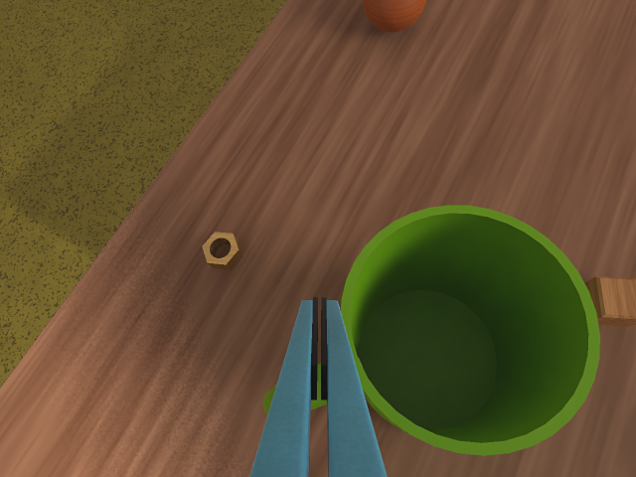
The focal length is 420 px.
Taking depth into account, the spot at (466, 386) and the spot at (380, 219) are 10 cm apart.
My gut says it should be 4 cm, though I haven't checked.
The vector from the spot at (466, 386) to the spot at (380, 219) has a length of 10 cm.
